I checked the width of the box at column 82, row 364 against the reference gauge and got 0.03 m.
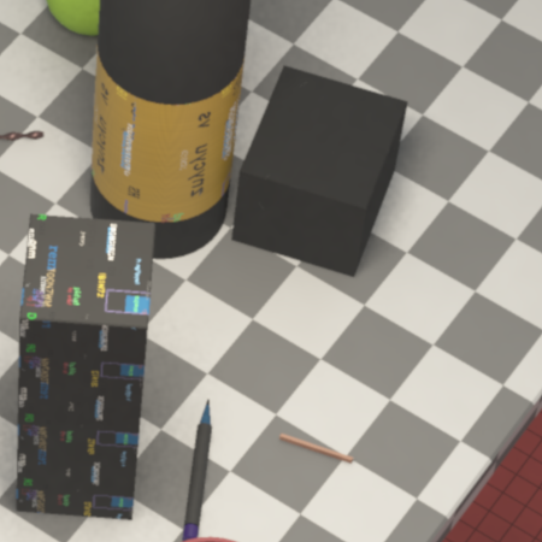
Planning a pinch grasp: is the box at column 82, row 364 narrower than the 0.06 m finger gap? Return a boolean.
True
